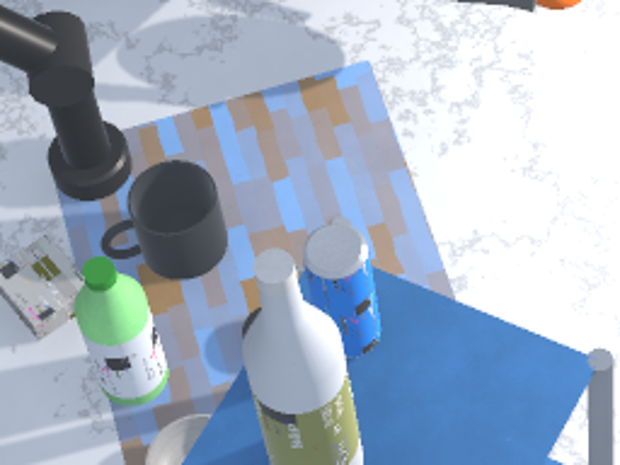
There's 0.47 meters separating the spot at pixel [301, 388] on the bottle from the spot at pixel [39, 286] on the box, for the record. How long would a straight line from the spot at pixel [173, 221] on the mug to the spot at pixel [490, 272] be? It comes to 0.25 meters.
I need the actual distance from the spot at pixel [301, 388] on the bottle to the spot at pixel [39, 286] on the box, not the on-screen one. From what you told me, 0.47 meters.
